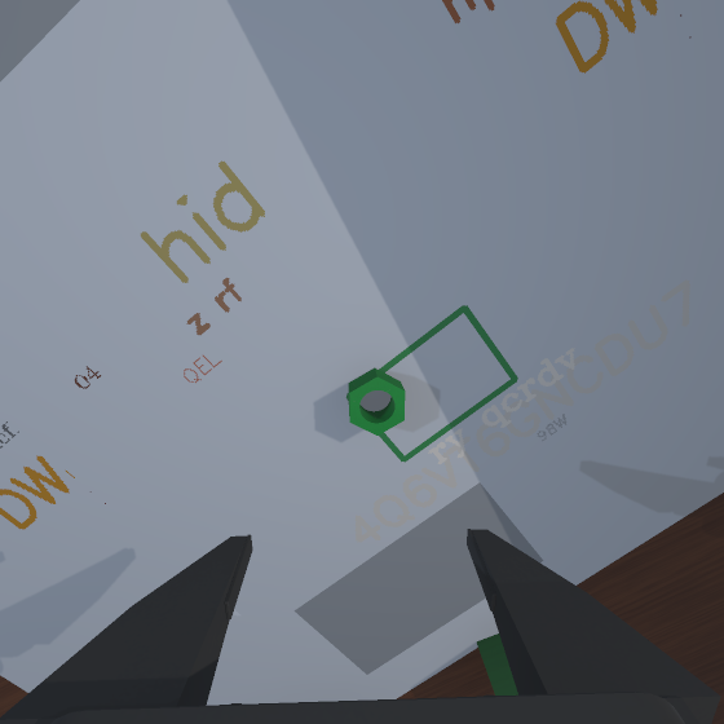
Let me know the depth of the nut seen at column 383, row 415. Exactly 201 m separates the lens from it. Roughly 201 mm. The 201 m figure must have the wrong number or unit.
